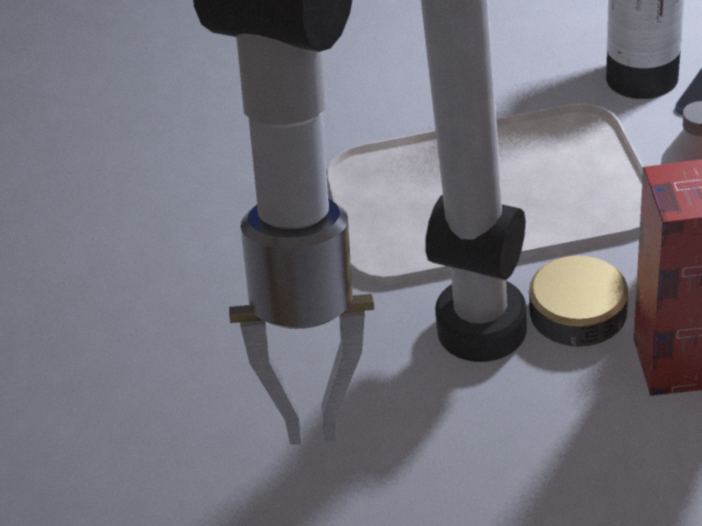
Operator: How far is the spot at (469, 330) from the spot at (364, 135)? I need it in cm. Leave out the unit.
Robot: 34
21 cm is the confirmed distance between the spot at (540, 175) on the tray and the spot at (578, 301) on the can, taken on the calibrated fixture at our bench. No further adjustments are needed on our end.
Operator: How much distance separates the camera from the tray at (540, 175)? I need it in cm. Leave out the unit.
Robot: 127
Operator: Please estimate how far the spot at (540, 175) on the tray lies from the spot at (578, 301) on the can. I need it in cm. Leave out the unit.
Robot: 21
